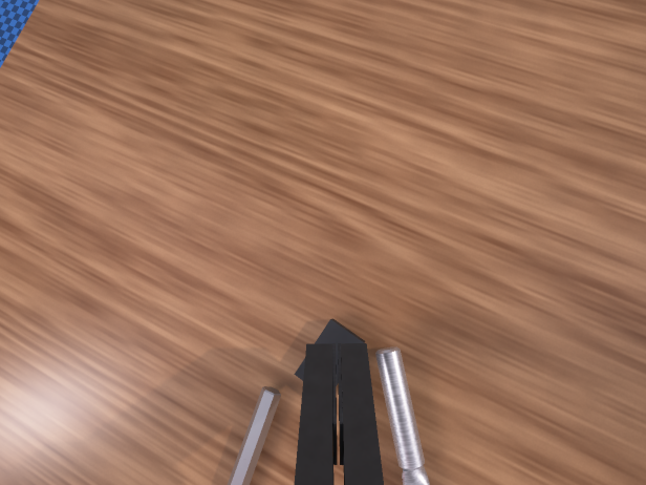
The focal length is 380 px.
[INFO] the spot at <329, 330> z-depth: 17 cm
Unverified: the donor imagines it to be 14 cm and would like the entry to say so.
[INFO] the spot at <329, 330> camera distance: 17 cm
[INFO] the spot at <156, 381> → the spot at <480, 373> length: 16 cm
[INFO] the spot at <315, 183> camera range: 20 cm
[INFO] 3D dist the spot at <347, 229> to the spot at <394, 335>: 6 cm
